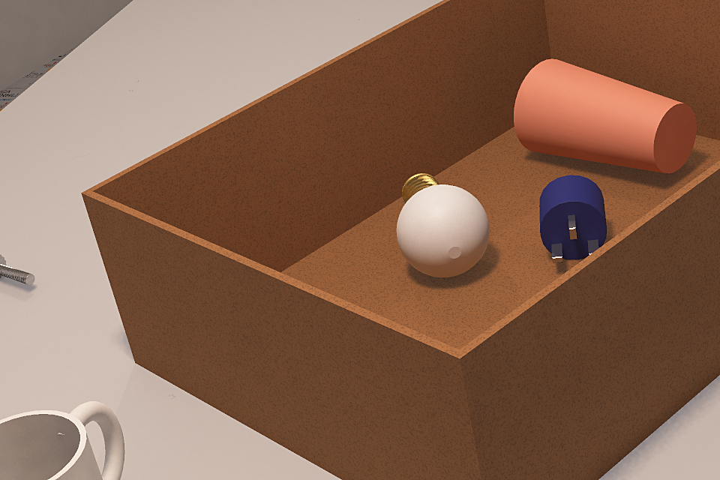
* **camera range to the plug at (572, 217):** 0.86 m
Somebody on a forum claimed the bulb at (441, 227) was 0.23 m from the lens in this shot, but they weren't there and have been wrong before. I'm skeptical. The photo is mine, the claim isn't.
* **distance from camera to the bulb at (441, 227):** 0.85 m
